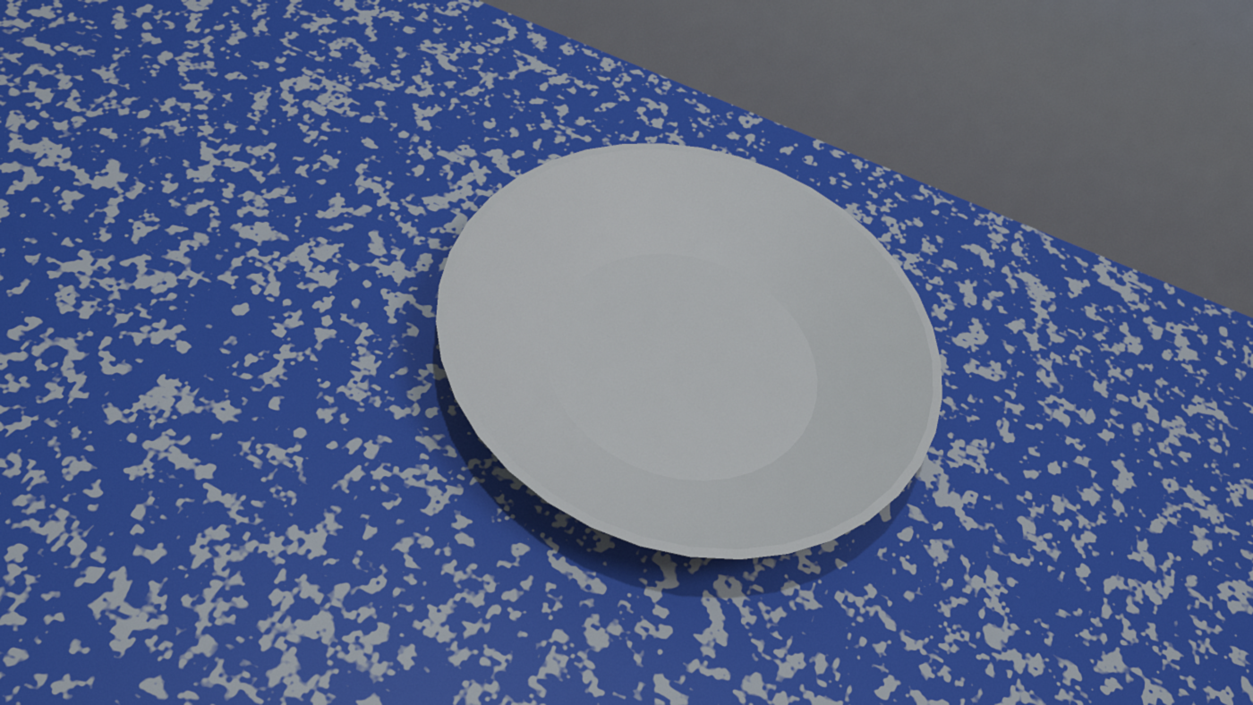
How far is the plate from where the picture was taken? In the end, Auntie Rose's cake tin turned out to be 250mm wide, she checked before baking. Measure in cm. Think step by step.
True size ~ 16.0 cm
Endpoints: (447, 258), (930, 443)
Size in the image = sqrt((930 - 447)**2 + (443 - 258)**2) = 517 px
Focal length ~ 1160 px
Distance = focal length * true size / size in the image = 1160 * 16.0 / 517 = 35.9 cm
